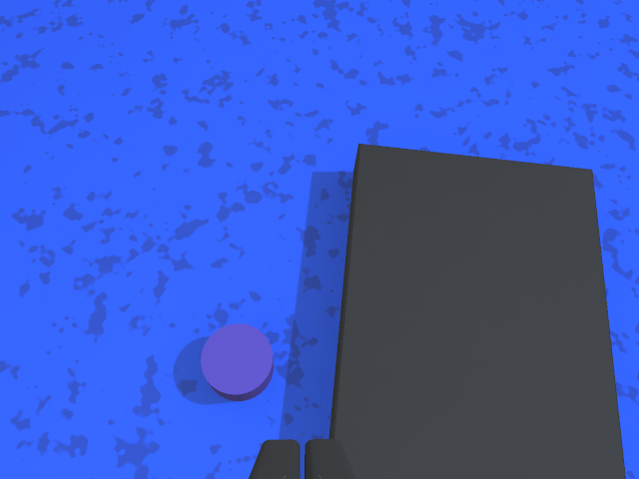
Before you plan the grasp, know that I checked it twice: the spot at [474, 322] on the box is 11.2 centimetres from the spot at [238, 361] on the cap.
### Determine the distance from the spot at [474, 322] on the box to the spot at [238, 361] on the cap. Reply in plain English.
No need to estimate: it's 11.2 centimetres.

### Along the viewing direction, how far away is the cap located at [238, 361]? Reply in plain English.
That's 27.3 centimetres.

